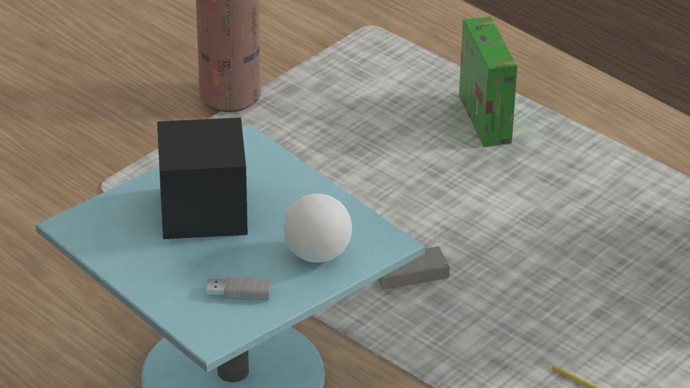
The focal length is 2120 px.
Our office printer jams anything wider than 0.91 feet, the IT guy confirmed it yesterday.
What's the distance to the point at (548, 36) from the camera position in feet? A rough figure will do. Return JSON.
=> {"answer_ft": 11}
